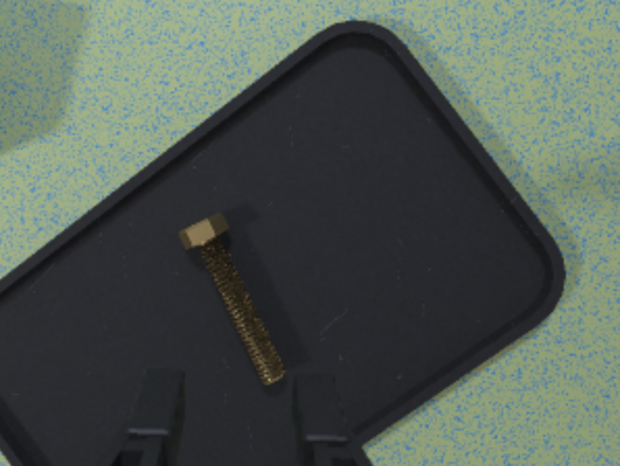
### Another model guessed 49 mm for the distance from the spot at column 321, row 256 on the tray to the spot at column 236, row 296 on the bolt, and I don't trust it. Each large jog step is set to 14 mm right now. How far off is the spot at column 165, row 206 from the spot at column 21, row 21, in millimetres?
111 mm

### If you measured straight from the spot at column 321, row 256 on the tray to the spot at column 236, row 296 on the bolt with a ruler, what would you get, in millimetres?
43 mm

